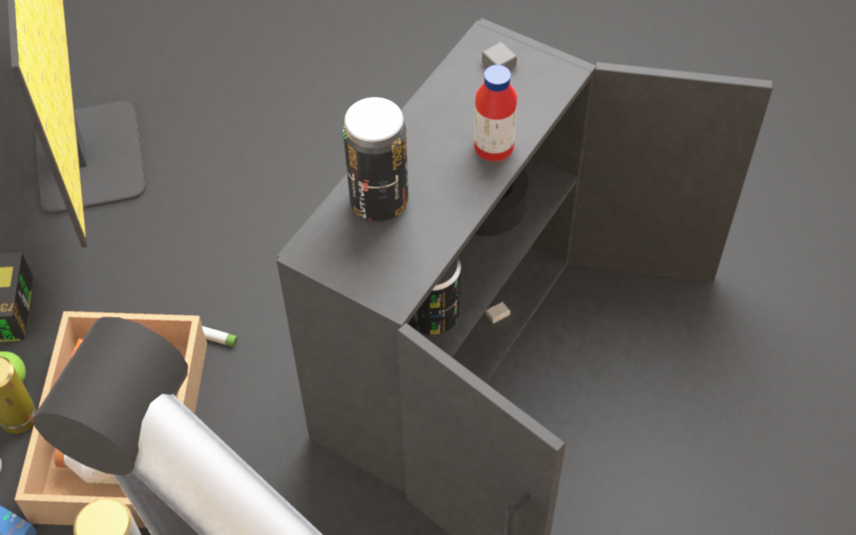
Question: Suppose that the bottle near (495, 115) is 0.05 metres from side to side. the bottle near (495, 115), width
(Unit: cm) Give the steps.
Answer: Actual span ≈ 5.0 cm, as given
Answer: 5.0 cm
